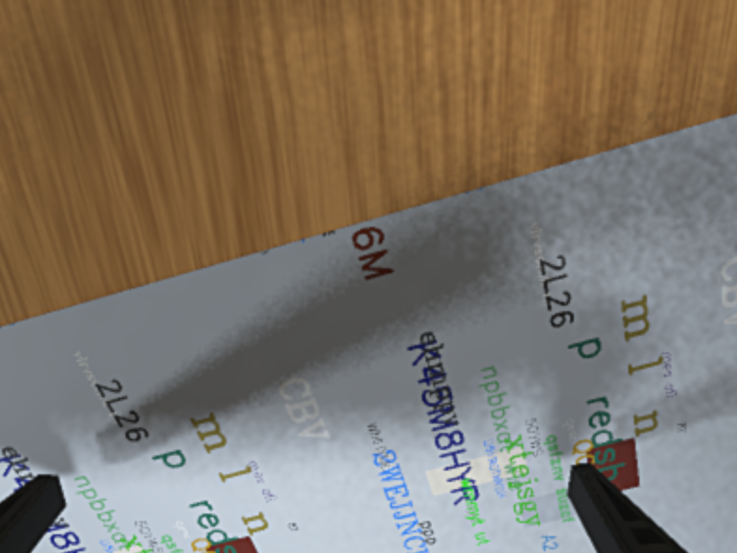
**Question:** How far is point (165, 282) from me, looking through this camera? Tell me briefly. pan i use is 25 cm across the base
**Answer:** Roughly 9 cm from the viewpoint.

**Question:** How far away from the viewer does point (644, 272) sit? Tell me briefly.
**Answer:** About 9.1 cm.

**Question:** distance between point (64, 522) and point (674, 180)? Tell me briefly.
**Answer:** Straight line: 13.5 cm.

